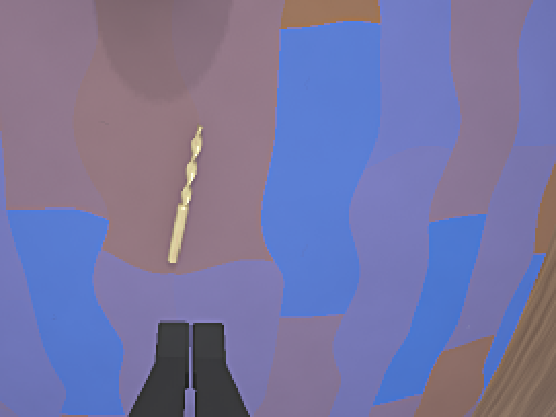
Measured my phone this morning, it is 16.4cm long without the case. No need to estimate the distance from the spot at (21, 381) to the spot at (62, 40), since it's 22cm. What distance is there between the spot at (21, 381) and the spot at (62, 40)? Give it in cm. It comes to 22 cm.
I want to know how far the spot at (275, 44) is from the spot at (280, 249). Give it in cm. I get 10.2 cm.
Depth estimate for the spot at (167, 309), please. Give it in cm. It's 24.3 cm away.
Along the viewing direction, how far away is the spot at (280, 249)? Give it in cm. Depth: 23.6 cm.
